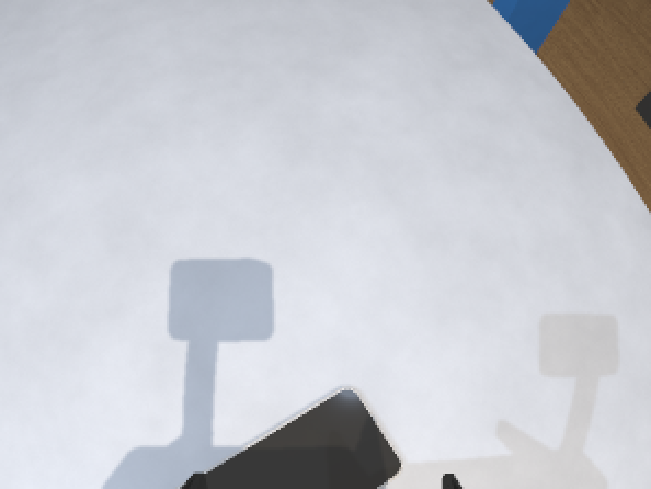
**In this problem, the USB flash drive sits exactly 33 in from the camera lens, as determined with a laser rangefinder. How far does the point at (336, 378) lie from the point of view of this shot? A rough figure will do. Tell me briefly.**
Roughly 12 in.

